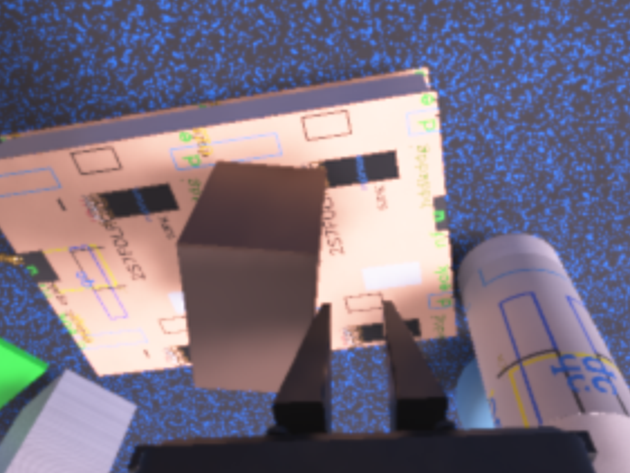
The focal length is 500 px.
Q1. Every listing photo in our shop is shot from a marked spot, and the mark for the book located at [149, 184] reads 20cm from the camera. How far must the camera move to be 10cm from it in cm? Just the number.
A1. 10

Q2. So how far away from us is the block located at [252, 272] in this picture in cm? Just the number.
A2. 15.4

